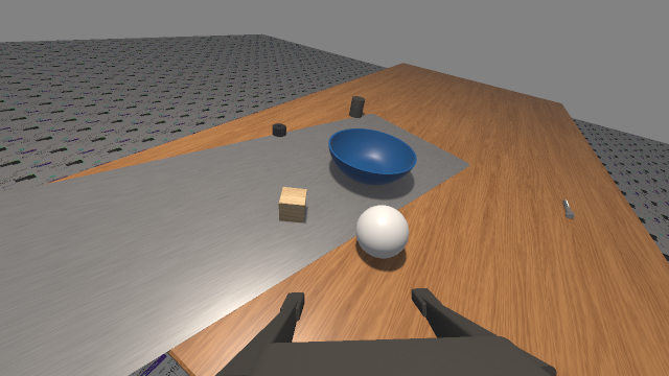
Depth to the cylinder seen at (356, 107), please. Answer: Around 565 millimetres.
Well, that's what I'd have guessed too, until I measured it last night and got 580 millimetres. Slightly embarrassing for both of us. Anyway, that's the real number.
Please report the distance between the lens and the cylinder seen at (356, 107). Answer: The stated value is 580 millimetres.
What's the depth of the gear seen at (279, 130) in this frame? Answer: 459 millimetres.
